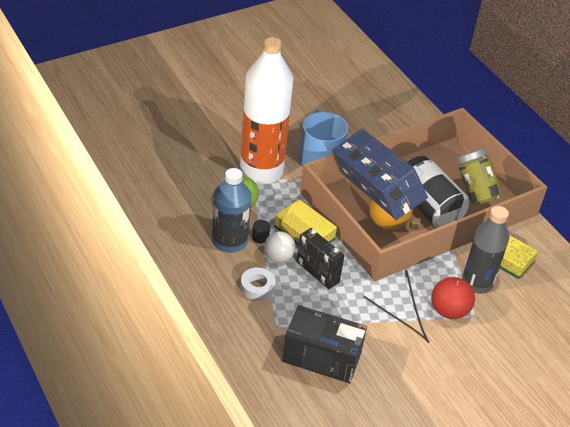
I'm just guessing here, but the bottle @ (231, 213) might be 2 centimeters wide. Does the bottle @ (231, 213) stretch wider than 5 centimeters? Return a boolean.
true
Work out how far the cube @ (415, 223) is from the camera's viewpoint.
204 centimeters
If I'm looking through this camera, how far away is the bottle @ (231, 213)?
193 centimeters
